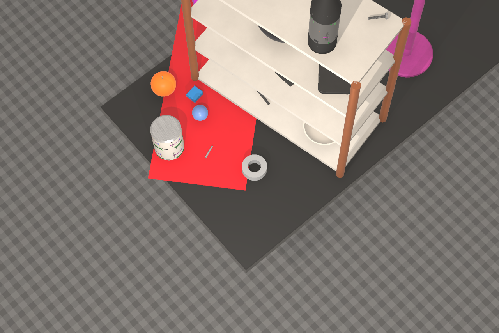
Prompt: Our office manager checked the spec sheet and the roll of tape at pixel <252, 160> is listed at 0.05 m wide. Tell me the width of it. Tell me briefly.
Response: 0.05 m

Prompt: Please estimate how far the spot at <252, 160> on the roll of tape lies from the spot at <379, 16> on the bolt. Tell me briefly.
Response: Straight line: 0.45 m.

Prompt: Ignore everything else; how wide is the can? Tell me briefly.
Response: 0.06 m wide.

